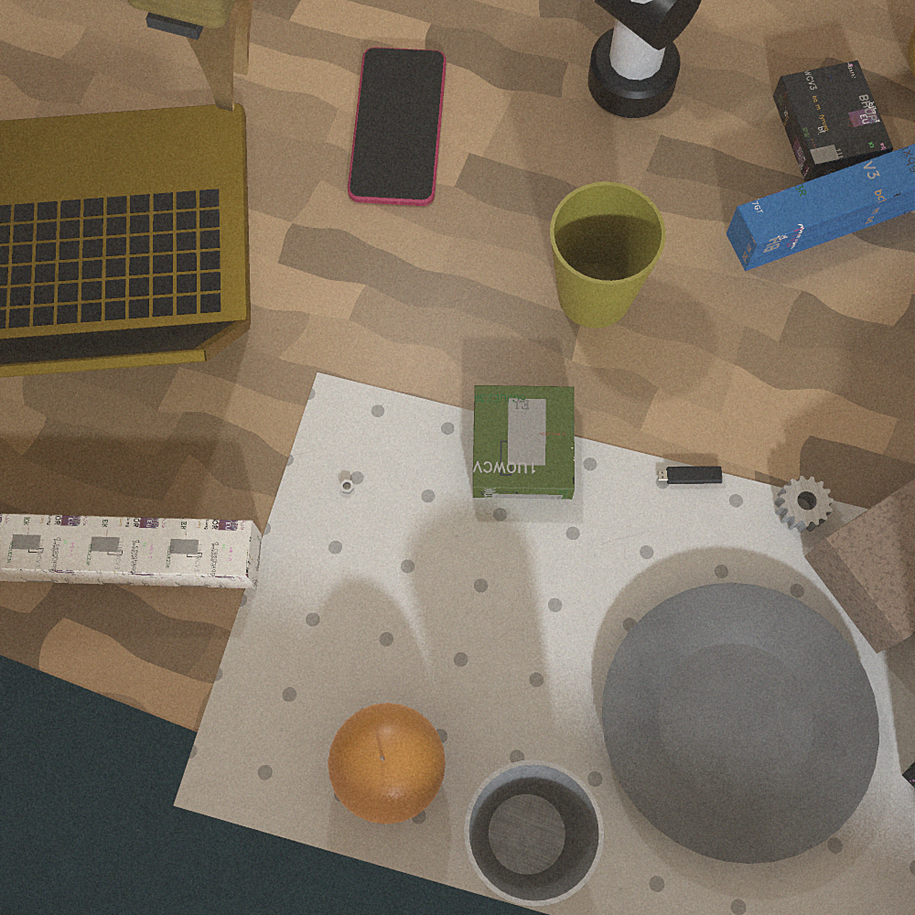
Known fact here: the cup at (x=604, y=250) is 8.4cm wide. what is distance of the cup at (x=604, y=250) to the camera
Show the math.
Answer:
Actual size ≈ 8.4 cm (your figure)
Opposite edges: (550, 222), (645, 279)
Size in the image = sqrt((645 - 550)^2 + (279 - 222)^2) = 111 px
Focal length ≈ 1180 px
Distance from the camera = focal length * actual size / size in the image = 1180 * 8.4 / 111 = 89.3 cm
